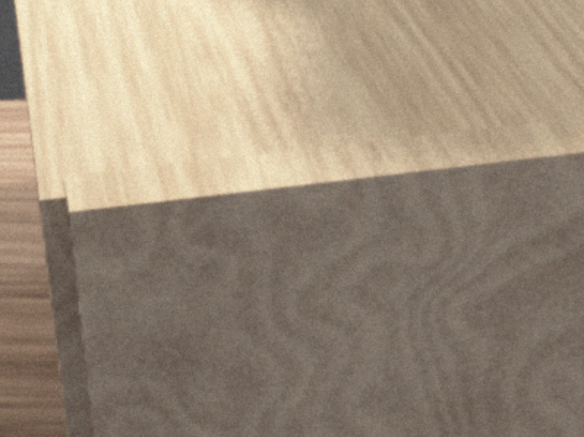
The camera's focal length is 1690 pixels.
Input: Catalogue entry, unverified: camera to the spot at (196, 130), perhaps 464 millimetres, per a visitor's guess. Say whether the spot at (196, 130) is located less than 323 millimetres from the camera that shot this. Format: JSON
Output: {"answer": true}
